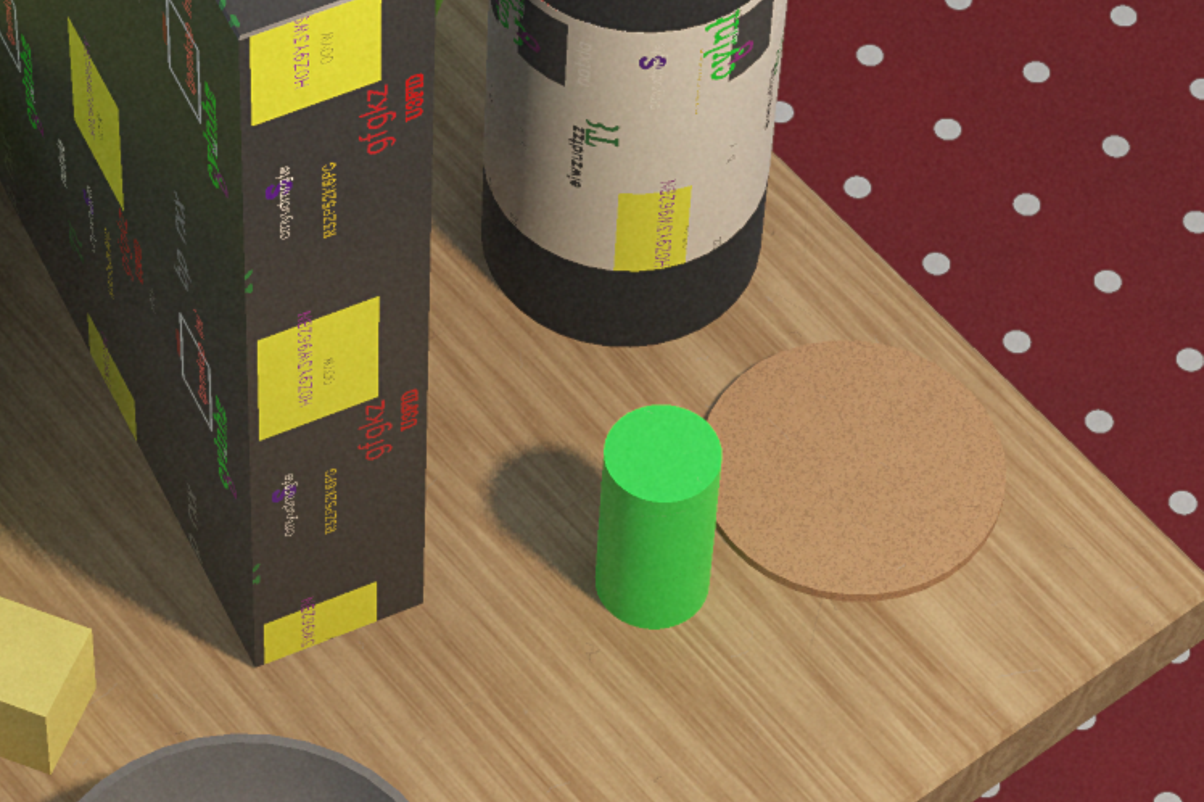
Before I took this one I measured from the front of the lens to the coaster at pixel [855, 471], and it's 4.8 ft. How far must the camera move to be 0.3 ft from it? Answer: 4.5 ft
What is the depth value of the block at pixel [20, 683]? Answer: 4.6 ft
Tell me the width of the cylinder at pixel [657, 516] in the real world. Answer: 0.1 ft
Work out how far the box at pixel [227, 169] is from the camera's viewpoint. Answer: 4.2 ft
